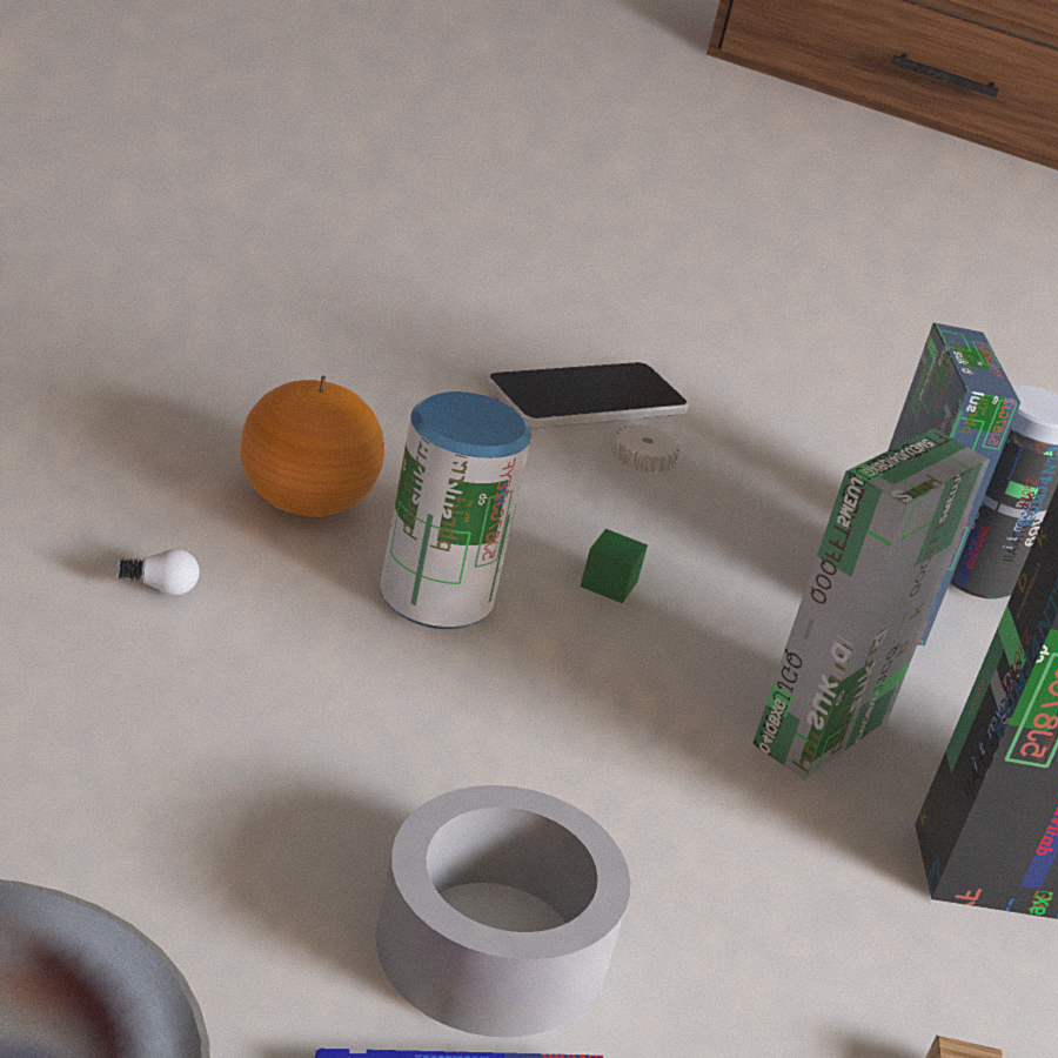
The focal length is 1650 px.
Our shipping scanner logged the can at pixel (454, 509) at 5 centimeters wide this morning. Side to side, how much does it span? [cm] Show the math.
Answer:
Physical span ≈ 5.0 cm (as stated)
Answer: 5.0 cm
